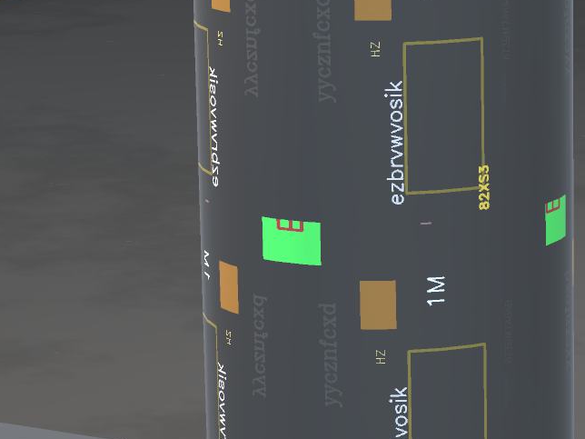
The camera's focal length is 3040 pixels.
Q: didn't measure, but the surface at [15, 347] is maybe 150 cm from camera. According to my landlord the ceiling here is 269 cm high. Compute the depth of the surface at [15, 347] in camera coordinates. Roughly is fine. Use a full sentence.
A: The surface at [15, 347] is at a depth of 133 cm.
